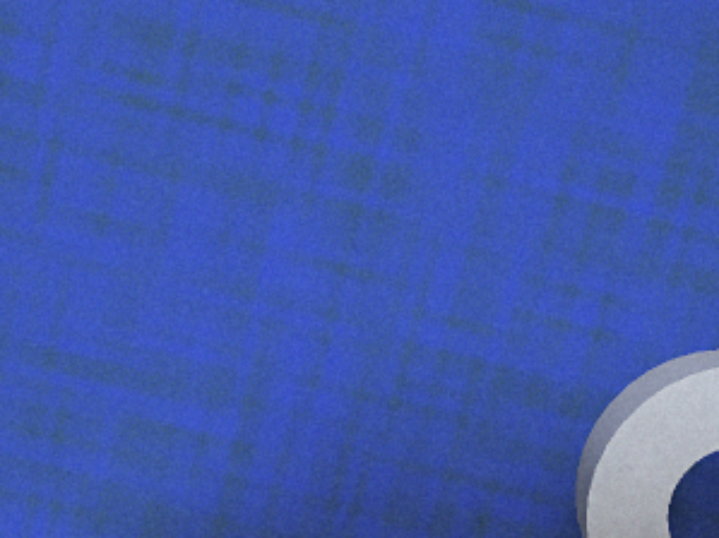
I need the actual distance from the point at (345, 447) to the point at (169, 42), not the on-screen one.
98 mm
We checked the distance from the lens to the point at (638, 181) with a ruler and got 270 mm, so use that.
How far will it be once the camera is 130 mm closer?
140 mm
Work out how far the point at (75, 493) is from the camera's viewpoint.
284 mm
